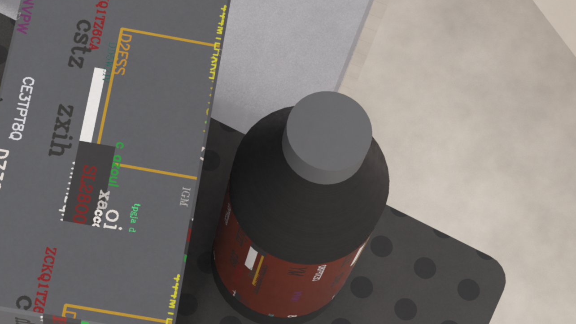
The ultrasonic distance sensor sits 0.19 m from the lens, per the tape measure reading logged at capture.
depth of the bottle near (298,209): 0.52 m
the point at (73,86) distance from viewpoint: 0.35 m
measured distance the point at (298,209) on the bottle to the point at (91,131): 0.18 m
